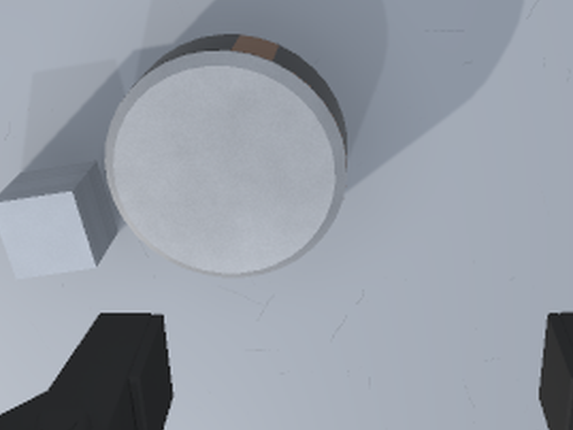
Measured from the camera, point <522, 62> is 30.4 cm away.
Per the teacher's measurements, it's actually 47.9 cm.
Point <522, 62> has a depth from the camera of 47.9 cm.
